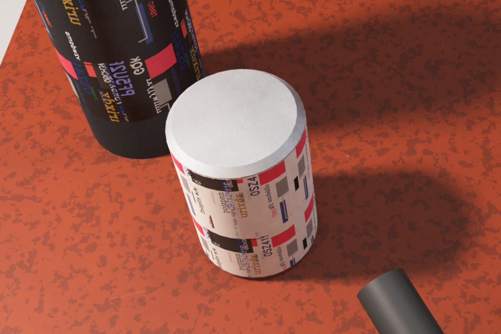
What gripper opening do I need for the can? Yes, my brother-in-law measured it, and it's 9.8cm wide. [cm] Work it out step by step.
Actual size: about 9.8 cm, as given
So the width is 9.8 cm.
